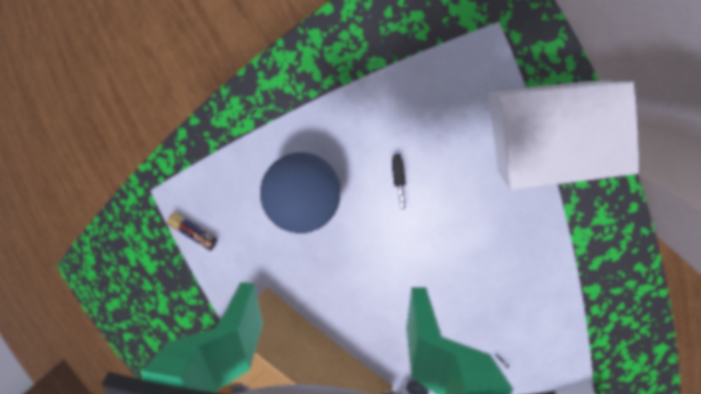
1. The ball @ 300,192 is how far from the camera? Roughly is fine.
23 cm.
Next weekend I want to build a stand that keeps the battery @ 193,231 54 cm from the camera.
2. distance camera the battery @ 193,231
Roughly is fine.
31 cm.
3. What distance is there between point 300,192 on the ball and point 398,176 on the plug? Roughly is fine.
7 cm.
